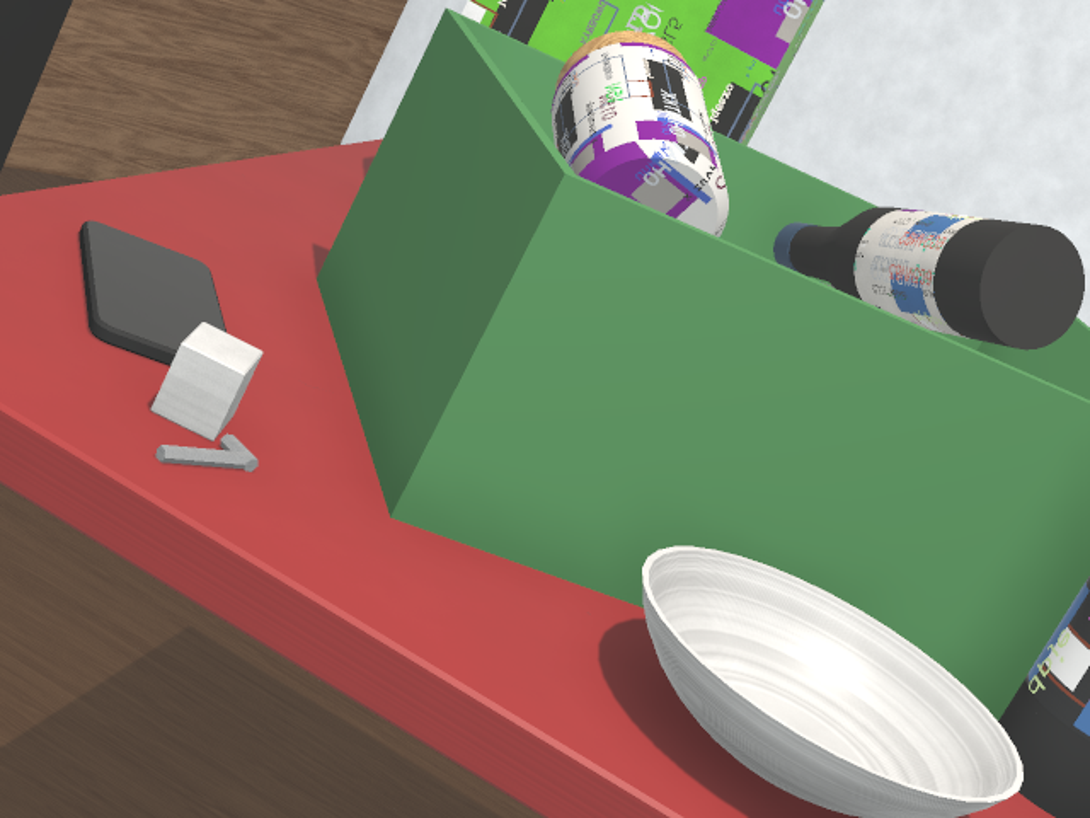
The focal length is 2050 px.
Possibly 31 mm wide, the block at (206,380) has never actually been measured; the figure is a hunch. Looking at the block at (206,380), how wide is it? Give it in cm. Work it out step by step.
Depth ~ 87.1 cm
Endpoints: (172, 364), (241, 398)
Apparent size = sqrt((241 - 172)**2 + (398 - 364)**2) = 77 px
True size = depth * apparent size / focal length = 87.1 * 77 / 2050 = 3.3 cm
